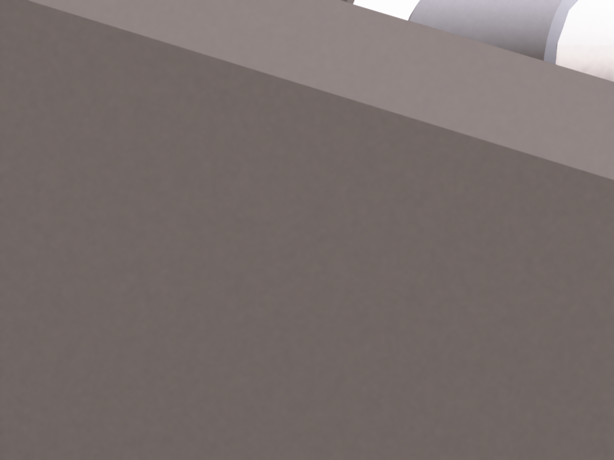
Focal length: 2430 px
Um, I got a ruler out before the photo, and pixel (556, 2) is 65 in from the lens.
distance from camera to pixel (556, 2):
65 in.
